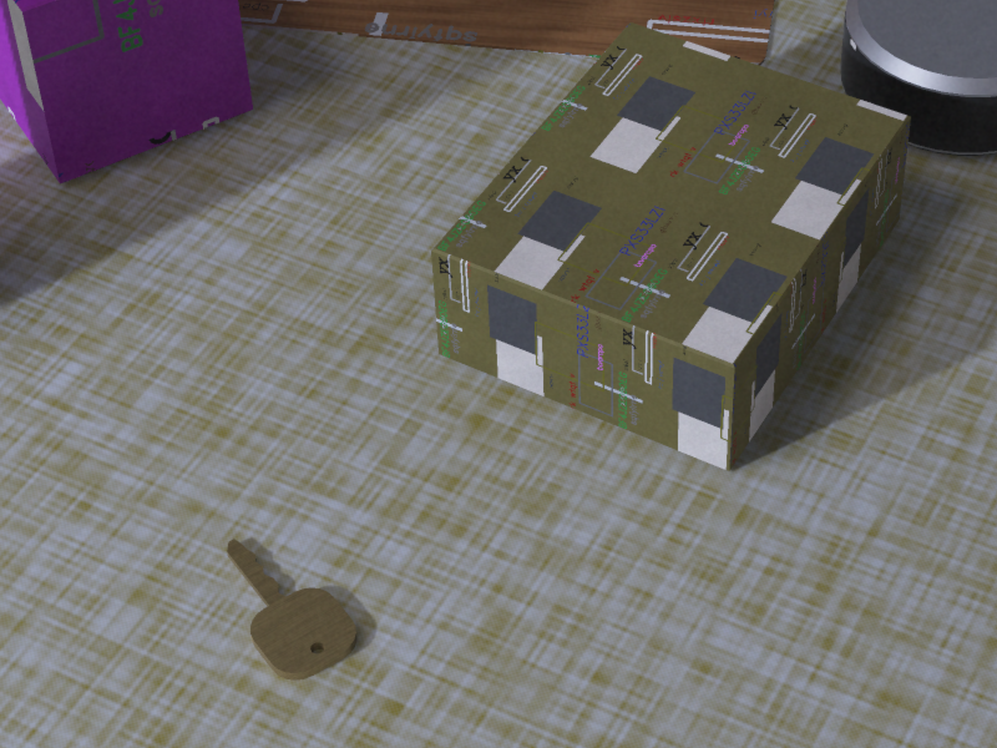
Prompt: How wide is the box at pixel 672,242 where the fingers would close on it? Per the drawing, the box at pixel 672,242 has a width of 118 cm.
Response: That 118 cm doesn't fit this picture. I'd estimate 118 mm.

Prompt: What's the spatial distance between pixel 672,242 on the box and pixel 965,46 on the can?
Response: 153 mm

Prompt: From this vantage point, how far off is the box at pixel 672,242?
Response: 732 mm

